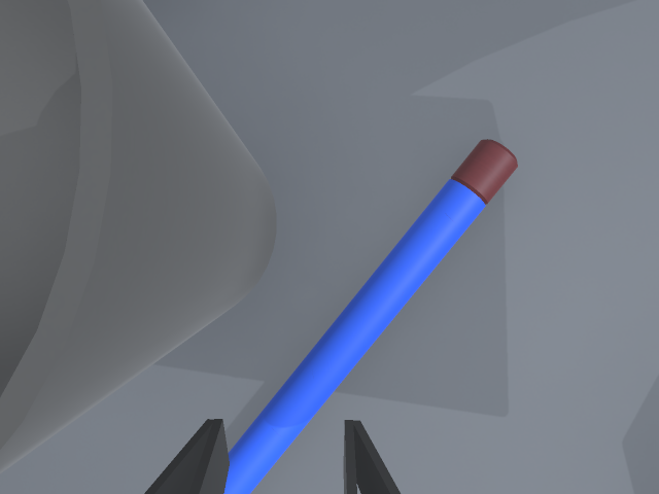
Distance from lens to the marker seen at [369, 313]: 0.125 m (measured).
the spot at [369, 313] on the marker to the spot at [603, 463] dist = 0.077 m.
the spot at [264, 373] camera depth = 0.142 m.
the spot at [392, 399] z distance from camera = 0.136 m.
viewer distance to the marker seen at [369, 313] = 0.125 m.
